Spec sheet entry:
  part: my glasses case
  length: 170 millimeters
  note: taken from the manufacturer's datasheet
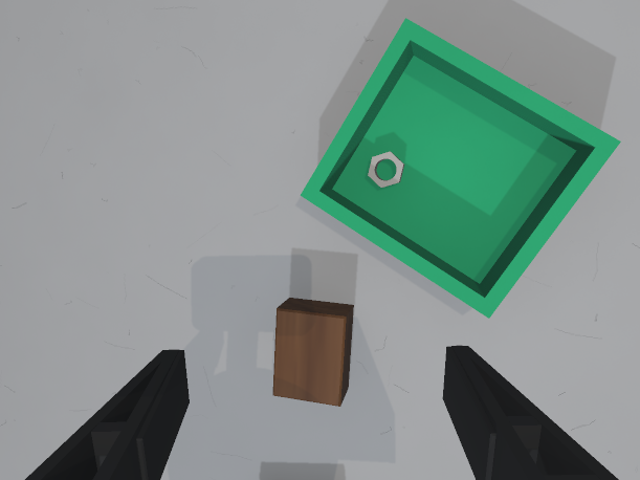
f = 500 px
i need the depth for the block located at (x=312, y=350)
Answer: 258 millimeters.
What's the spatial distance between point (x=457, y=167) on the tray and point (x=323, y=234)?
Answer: 78 millimeters.
